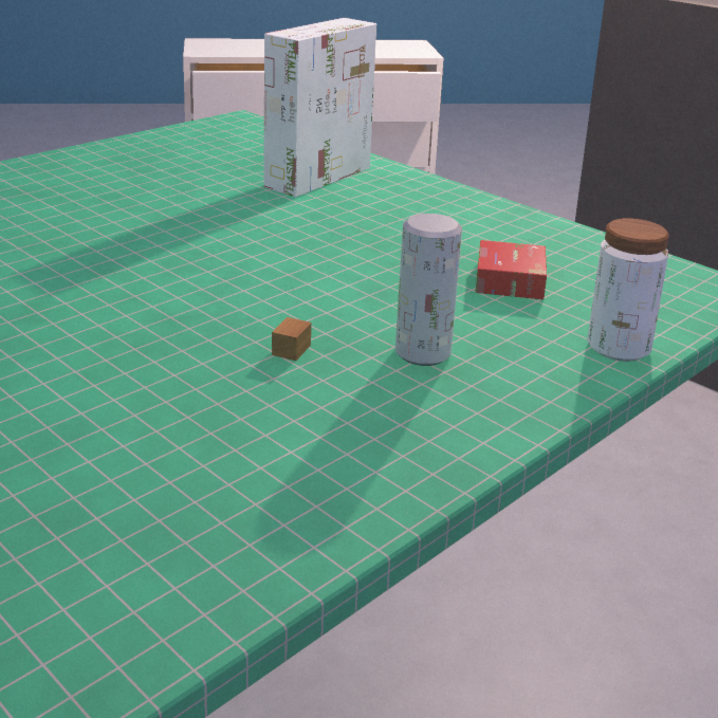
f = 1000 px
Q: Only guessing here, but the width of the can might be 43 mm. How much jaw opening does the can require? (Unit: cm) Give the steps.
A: Distance from the camera ≈ 90.1 cm
Endpoints: (398, 287), (455, 291)
Span in the image = sqrt((455 - 398)^2 + (291 - 287)^2) = 57 px
Actual span = distance from the camera * span in the image / focal length = 90.1 * 57 / 1000 = 5.1 cm
